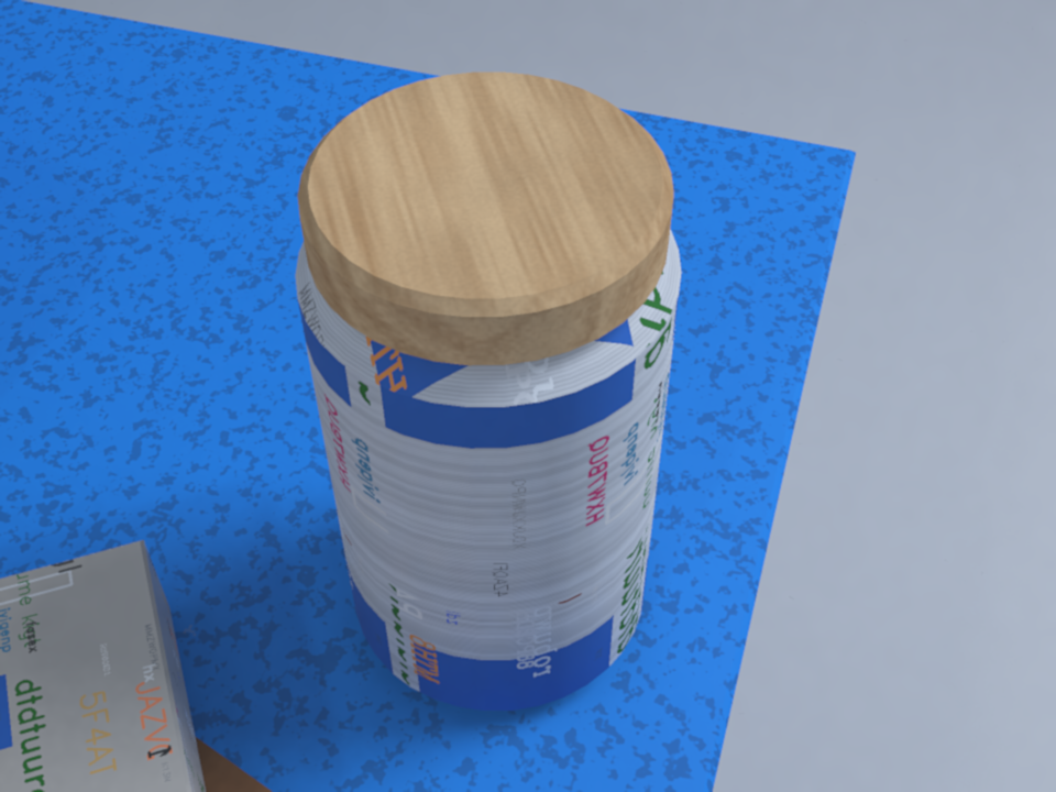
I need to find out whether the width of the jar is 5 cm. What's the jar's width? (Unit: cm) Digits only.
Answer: 6.4
